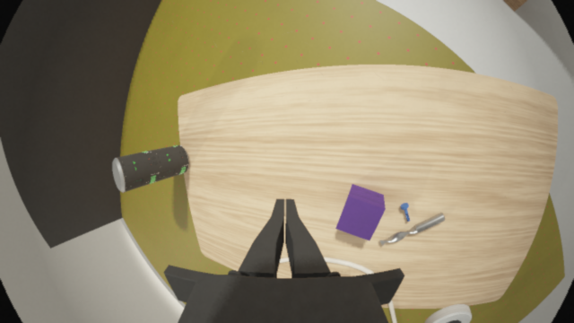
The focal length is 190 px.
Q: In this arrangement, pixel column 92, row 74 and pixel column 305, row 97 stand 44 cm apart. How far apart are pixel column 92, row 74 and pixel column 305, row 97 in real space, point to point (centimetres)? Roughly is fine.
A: 44 cm
